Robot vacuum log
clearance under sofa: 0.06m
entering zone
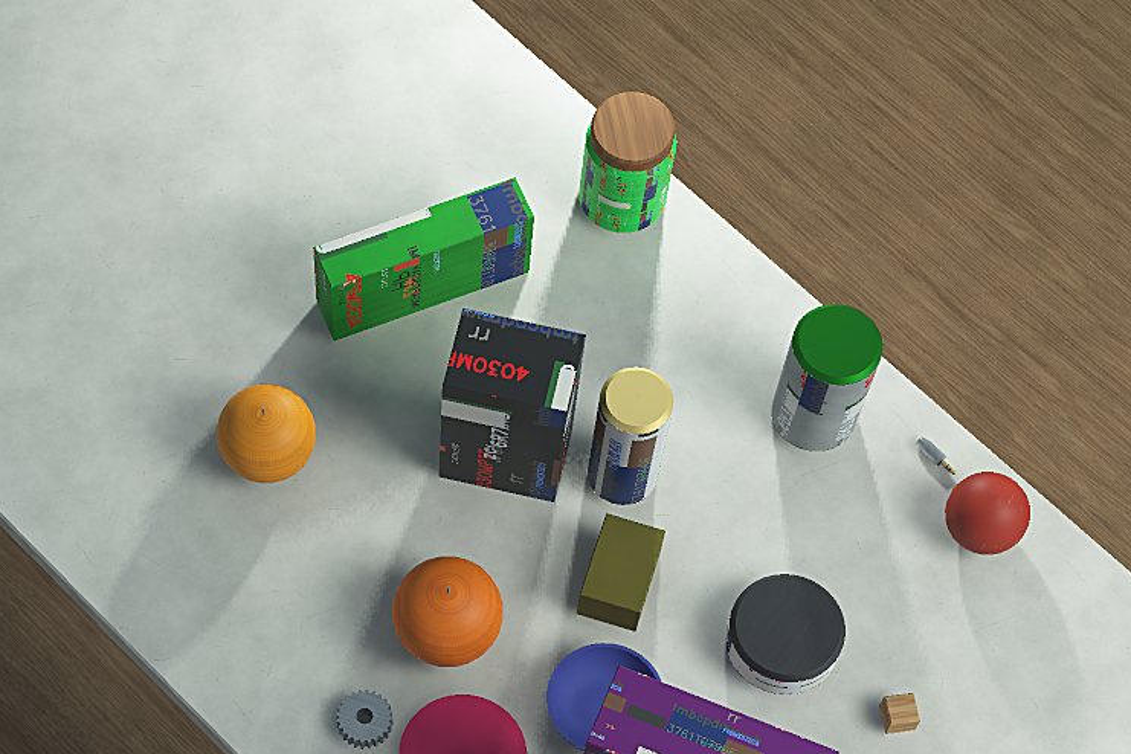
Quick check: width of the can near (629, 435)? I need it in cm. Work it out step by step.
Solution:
Depth: about 186.7 cm
Endpoints: (594, 429), (665, 443)
Span in the image = sqrt((665 - 594)^2 + (443 - 429)^2) = 72 px
Focal length: about 2590 px
Real span = depth * span in the image / focal length = 186.7 * 72 / 2590 = 5.2 cm
